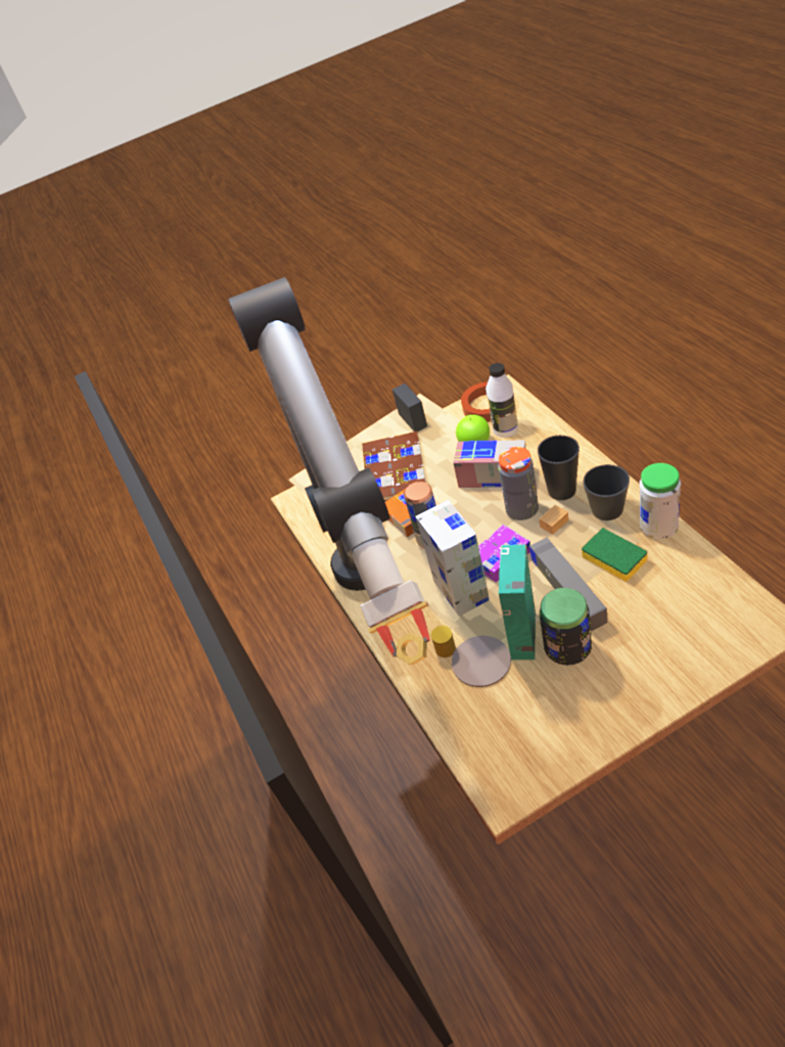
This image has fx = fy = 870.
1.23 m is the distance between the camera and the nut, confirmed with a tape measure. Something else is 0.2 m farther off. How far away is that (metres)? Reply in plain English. That comes to 1.43 m.
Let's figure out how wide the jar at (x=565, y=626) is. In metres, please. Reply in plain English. Measured across, the jar at (x=565, y=626) comes to 0.07 m.
